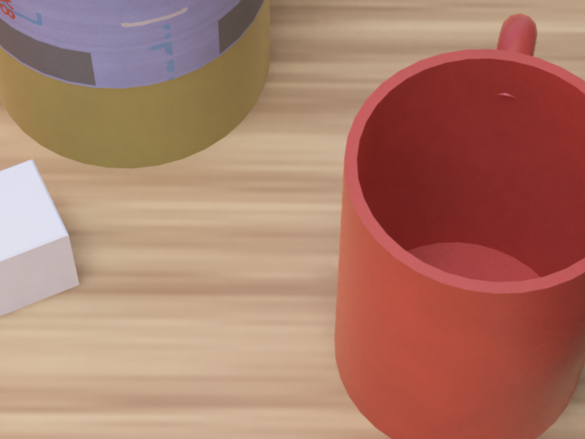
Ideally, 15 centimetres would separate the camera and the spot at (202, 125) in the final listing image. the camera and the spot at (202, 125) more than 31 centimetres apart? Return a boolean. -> True
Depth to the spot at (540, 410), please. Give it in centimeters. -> 42 centimetres
